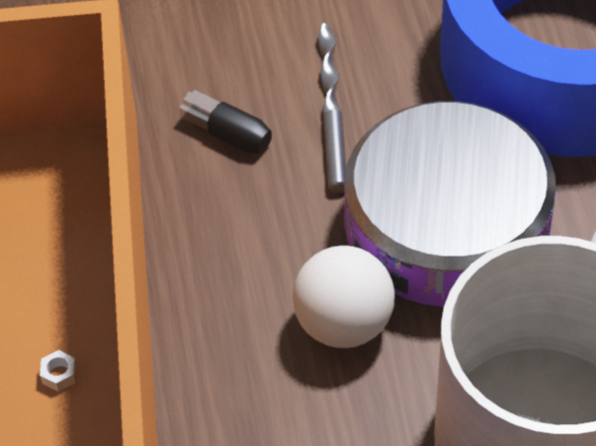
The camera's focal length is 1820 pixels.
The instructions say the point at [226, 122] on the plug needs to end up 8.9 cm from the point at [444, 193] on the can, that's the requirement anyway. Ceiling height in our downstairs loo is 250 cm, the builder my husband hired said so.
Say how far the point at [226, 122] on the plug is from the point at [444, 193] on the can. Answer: 10.7 cm
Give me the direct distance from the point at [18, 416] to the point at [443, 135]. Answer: 20.3 cm
